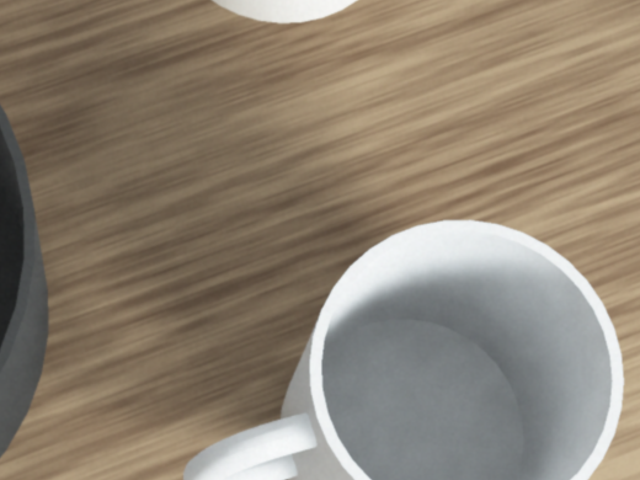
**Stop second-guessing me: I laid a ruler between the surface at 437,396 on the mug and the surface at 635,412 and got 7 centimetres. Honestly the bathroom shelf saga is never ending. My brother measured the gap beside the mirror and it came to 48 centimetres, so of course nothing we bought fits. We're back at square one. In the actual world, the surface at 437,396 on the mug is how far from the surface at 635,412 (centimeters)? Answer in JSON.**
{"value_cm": 7}

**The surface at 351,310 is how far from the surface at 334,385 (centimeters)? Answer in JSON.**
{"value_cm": 4.6}

